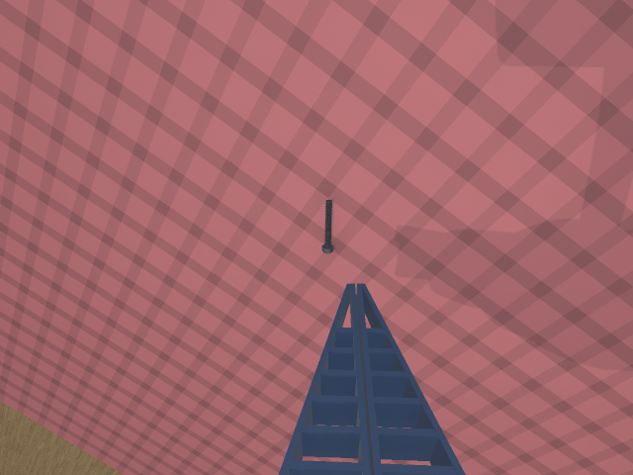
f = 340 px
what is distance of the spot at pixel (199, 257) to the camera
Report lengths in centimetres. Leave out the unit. 23.8
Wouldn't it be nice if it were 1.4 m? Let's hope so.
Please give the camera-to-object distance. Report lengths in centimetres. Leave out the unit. 23.8
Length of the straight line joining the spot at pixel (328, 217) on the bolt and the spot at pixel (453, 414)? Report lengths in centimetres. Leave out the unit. 17.7
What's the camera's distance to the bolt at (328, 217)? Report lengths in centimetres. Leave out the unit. 19.8
